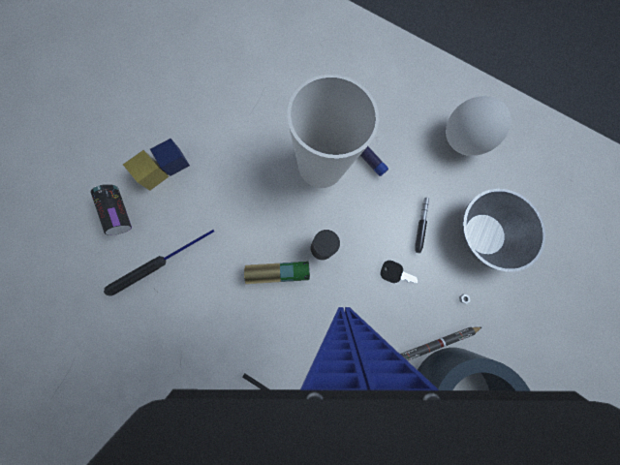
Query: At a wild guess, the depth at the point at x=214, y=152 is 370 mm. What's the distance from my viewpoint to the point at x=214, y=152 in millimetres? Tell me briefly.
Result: Along the camera's viewing axis, the point at x=214, y=152 is 340mm out.
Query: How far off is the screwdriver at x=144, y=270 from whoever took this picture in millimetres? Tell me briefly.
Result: In camera coordinates, the screwdriver at x=144, y=270 has a depth of 297mm.
